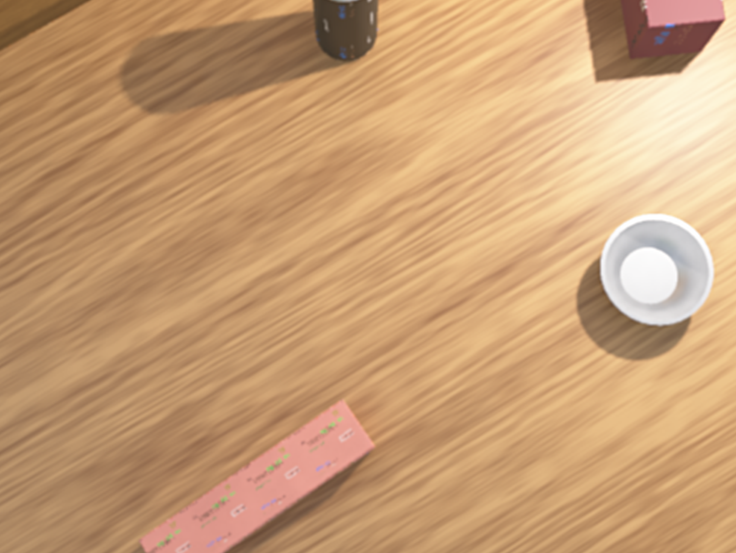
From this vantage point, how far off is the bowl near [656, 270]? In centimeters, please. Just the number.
100.8

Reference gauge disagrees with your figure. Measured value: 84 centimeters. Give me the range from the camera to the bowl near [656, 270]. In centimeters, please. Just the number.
84

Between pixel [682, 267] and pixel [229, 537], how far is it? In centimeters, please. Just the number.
35.3

